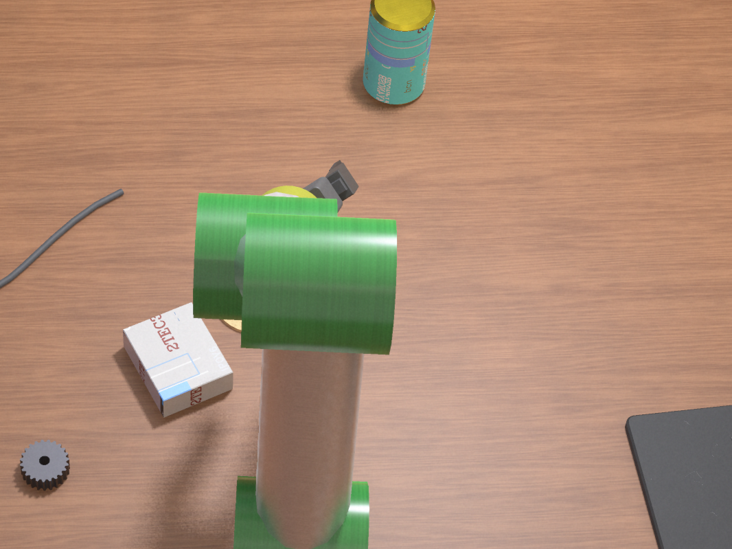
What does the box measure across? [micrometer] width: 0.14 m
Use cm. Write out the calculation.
Real size = 14.0 cm, as given
There's nothing to calculate: the width is 14.0 cm.
